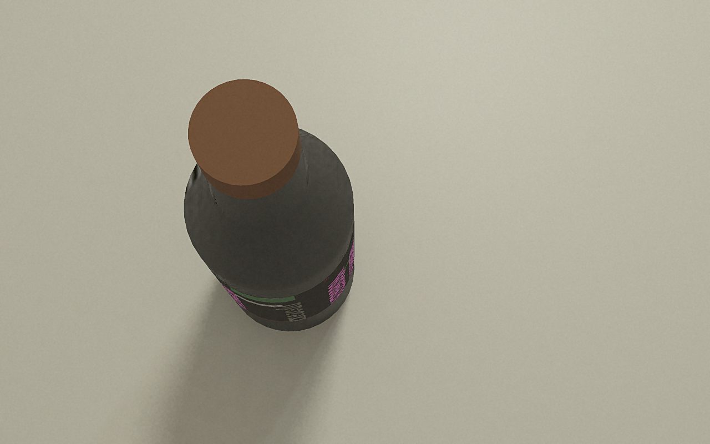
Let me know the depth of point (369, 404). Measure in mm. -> About 520 mm
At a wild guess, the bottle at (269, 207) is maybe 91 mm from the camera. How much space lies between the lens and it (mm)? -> About 335 mm
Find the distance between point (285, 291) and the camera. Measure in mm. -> About 401 mm
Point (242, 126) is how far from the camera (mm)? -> About 307 mm
